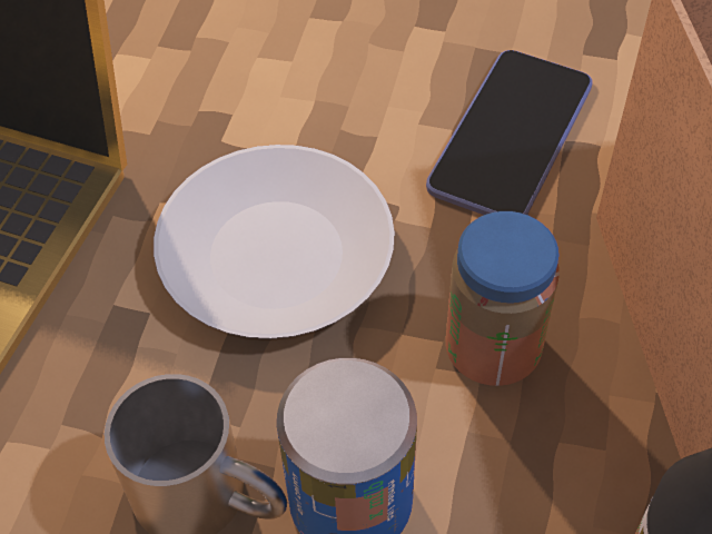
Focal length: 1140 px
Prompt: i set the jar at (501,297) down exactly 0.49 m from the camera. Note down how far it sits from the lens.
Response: 0.49 m

